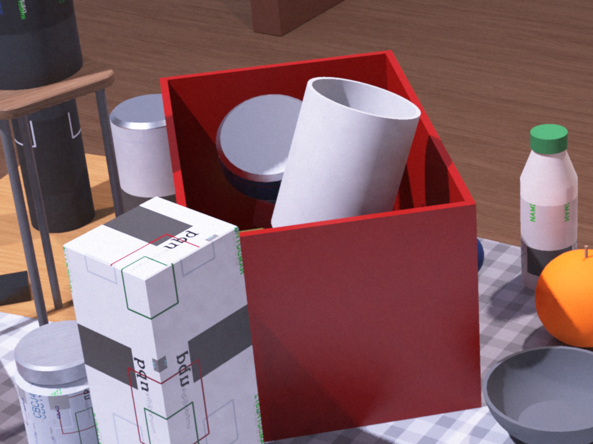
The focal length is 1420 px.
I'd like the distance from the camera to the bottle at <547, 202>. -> 114.5cm
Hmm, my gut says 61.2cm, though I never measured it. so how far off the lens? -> 114.5cm
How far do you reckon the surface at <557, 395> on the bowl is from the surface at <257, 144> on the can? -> 30.2cm
